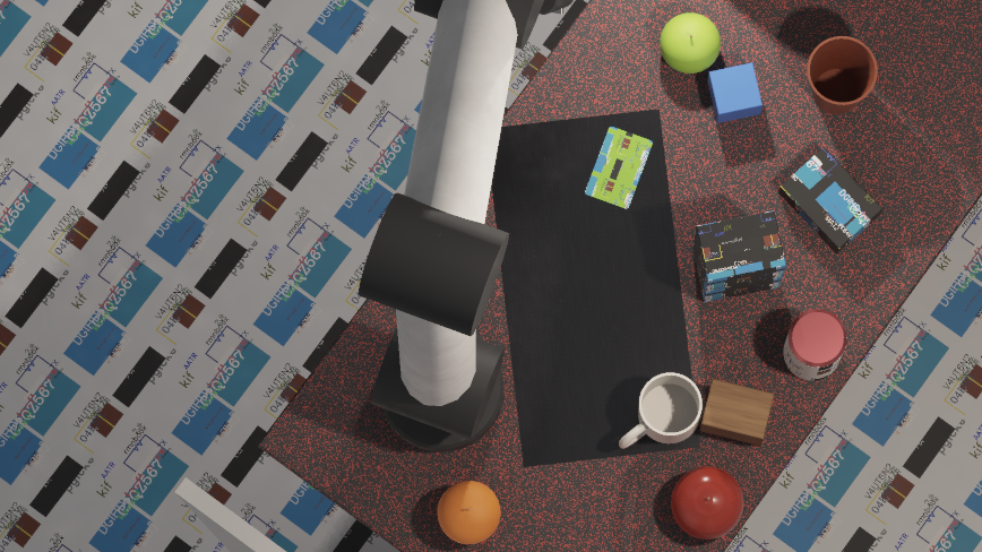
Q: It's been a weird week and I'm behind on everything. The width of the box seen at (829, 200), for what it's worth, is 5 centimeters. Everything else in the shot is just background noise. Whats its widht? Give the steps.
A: Actual size = 5.0 cm, as given
Answer: 5.0 cm
